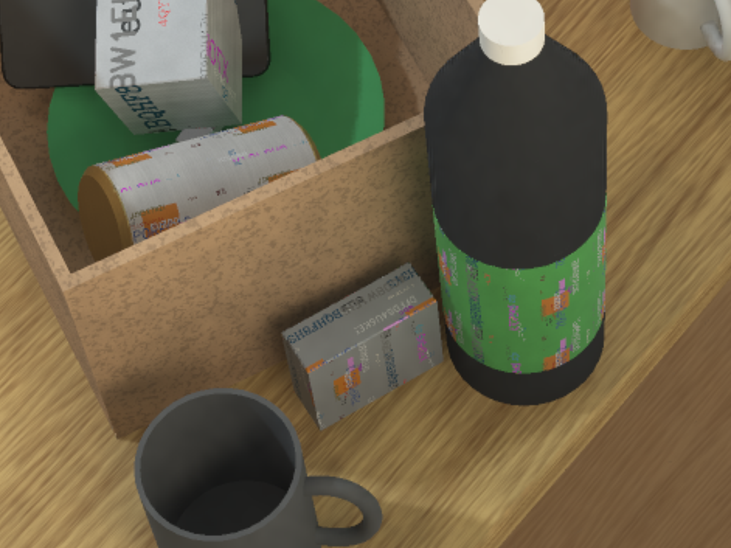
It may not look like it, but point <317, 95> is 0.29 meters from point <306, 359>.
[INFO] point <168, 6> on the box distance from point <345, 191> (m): 0.25
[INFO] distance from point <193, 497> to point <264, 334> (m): 0.13
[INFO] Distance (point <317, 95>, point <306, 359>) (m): 0.29
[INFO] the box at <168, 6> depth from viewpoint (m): 1.99
